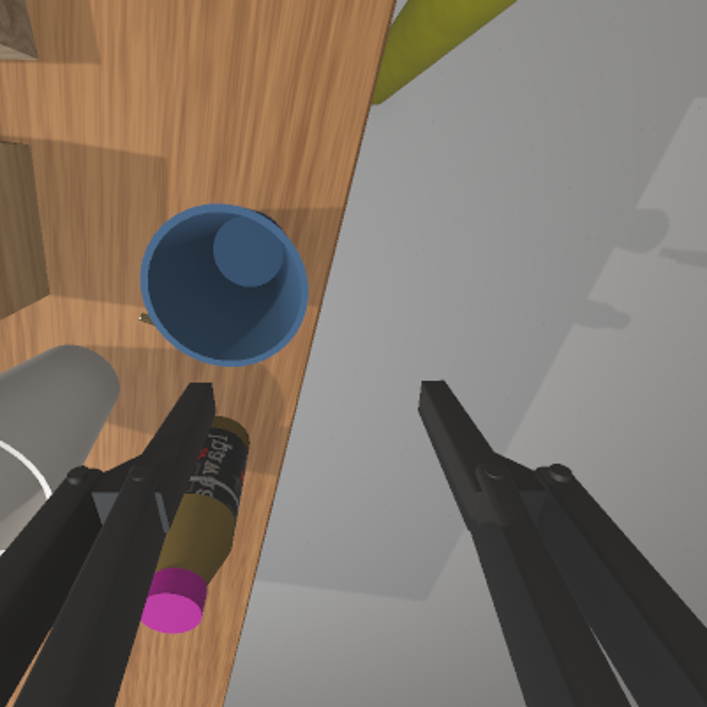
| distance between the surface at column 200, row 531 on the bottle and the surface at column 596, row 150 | 53.8 in. |
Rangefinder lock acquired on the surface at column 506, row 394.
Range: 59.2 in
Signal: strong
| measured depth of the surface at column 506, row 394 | 59.2 in. |
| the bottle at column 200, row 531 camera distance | 8.1 in. |
